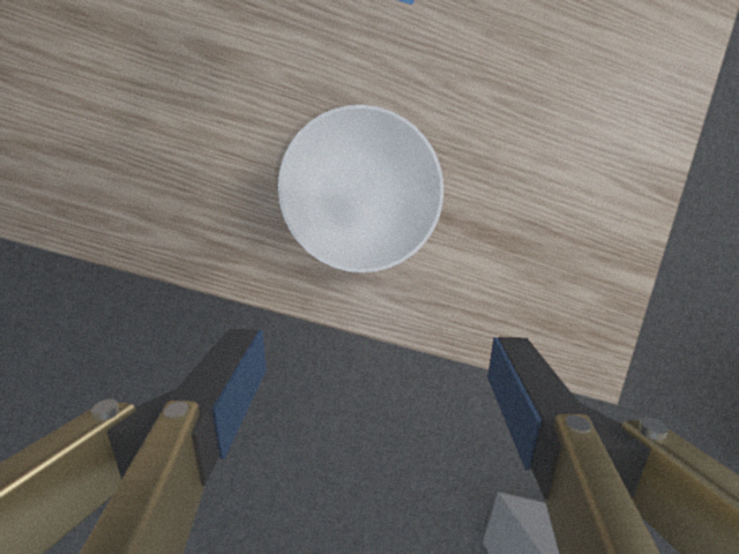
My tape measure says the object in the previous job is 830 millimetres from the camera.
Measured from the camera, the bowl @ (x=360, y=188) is 397 millimetres away.
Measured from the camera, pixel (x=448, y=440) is 1197 millimetres away.
